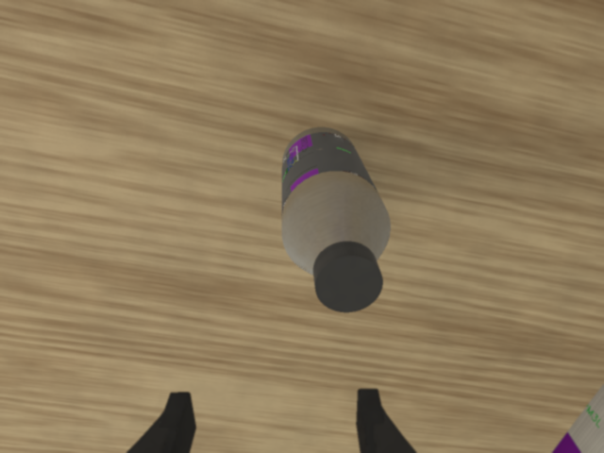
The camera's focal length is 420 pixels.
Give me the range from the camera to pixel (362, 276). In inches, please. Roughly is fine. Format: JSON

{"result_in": 7}

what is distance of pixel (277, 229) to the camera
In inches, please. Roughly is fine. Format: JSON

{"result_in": 14}

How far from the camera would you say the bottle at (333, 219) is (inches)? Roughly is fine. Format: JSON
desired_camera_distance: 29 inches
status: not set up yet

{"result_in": 8}

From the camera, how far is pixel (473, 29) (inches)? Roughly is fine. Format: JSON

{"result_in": 11}

